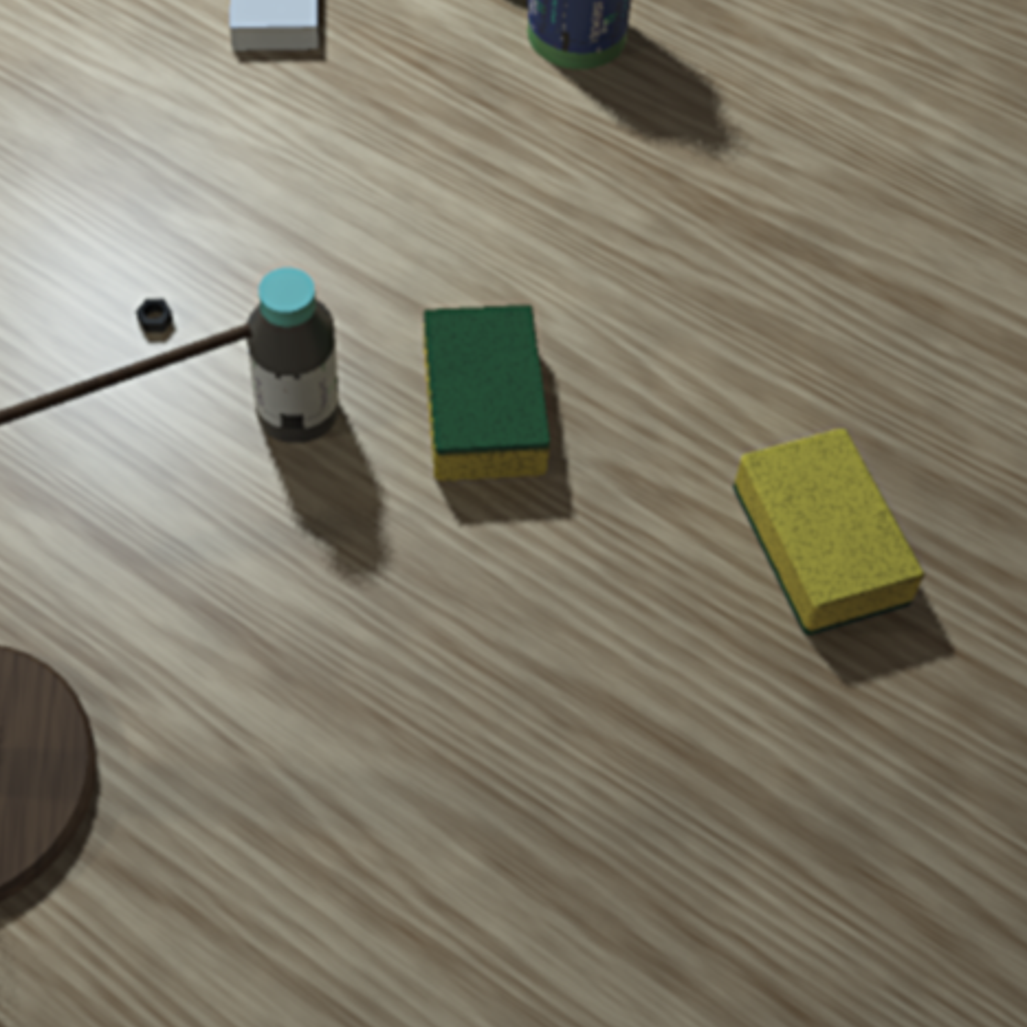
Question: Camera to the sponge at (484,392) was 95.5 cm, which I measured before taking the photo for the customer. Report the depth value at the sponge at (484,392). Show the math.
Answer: Depth ≈ 95.5 cm (given)
Answer: 95.5 cm
